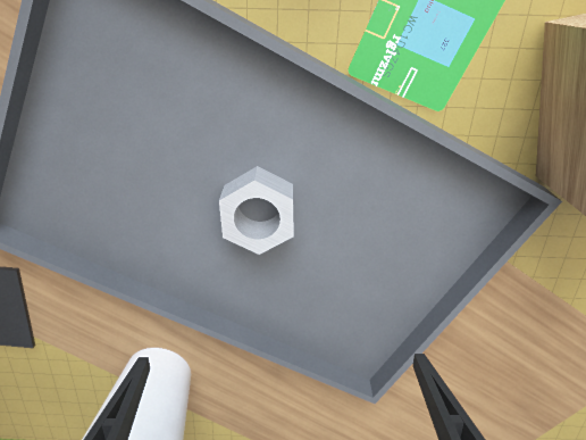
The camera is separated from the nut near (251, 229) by 9.9 inches.
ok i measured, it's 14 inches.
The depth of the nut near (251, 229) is 14 inches.
